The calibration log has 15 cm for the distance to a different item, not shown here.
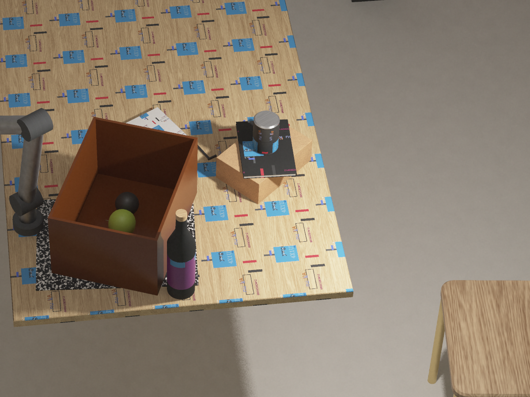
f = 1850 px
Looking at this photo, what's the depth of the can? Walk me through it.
Physical size ≈ 7.2 cm
Edges: (253, 131), (278, 133)
Size in the image = √((278 - 253)² + (133 - 131)²) = 25 px
Depth = focal length × physical size / size in the image = 1850 × 7.2 / 25 = 532.8 cm
